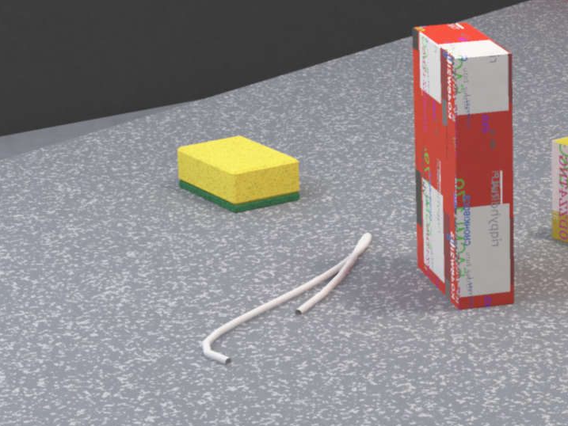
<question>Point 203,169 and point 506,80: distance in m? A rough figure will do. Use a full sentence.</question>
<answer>Going straight from point 203,169 to point 506,80 covers 0.4 m.</answer>
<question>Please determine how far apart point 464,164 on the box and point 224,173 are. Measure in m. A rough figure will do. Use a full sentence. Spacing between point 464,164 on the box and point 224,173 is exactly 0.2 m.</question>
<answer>Taking depth into account, point 464,164 on the box and point 224,173 are 0.2 m apart.</answer>
